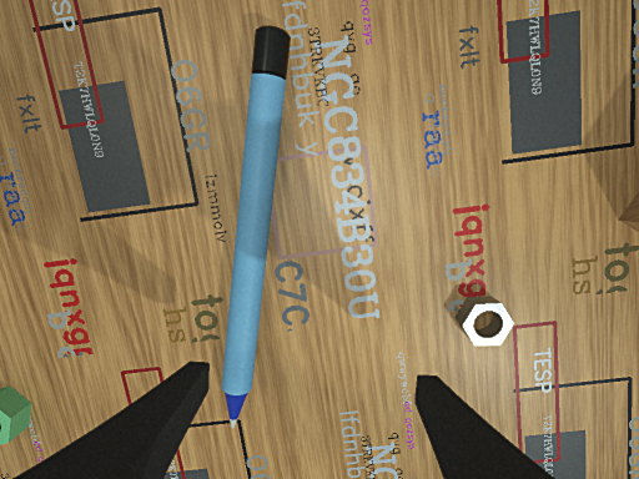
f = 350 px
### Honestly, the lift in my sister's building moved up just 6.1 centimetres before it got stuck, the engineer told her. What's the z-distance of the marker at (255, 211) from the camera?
The depth is 12.1 centimetres.

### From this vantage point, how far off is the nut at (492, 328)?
That's 13.5 centimetres.

